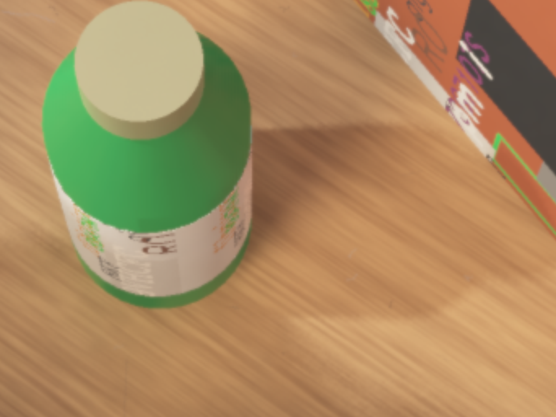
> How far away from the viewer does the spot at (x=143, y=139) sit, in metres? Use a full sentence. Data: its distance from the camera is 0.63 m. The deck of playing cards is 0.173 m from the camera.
The spot at (x=143, y=139) is at a depth of 0.63 m.
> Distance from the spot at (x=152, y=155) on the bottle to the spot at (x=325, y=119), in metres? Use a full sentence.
The distance from the spot at (x=152, y=155) on the bottle to the spot at (x=325, y=119) is 0.159 m.
